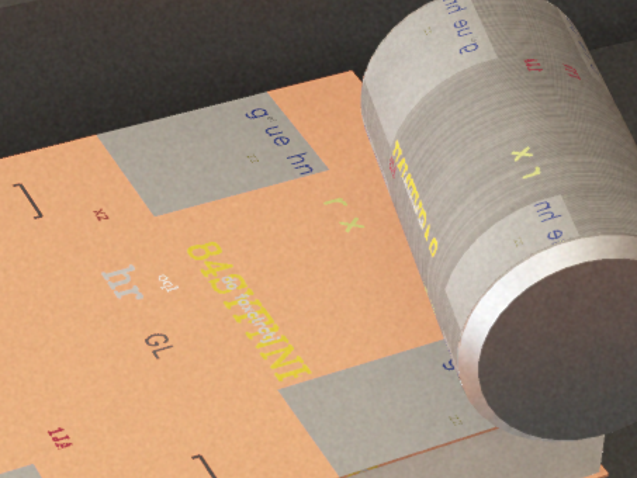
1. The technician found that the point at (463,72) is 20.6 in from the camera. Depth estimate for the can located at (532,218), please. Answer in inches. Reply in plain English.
19.1 in from the camera.
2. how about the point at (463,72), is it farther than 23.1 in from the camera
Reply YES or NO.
NO
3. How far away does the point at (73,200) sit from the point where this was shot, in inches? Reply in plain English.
22.1 in.
